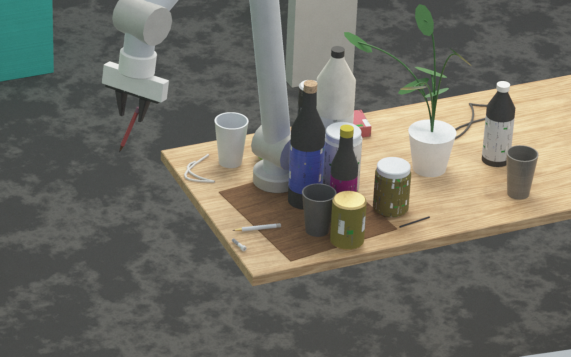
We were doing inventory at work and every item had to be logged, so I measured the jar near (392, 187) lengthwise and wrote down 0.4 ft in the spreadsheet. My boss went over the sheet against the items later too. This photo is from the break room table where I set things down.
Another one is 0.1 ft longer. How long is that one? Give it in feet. 0.5 ft
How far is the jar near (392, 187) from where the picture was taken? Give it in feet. 14.6 ft
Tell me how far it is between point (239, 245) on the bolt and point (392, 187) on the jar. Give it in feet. 1.1 ft
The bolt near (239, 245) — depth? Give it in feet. 14.4 ft
